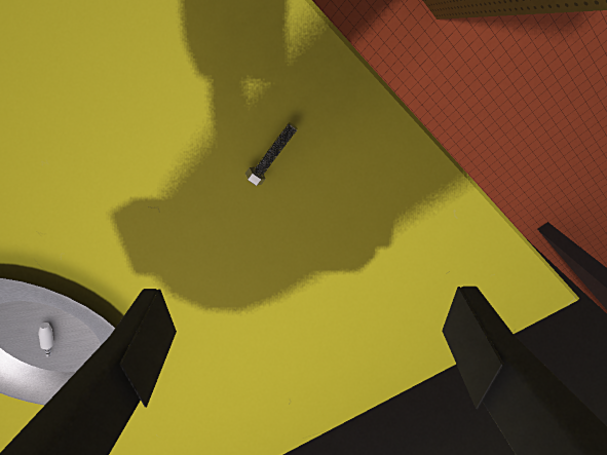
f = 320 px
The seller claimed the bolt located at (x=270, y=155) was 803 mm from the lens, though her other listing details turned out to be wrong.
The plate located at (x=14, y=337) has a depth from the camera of 240 mm.
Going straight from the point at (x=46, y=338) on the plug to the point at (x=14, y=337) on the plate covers 35 mm.
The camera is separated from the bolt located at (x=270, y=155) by 163 mm.
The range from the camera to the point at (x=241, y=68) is 147 mm.
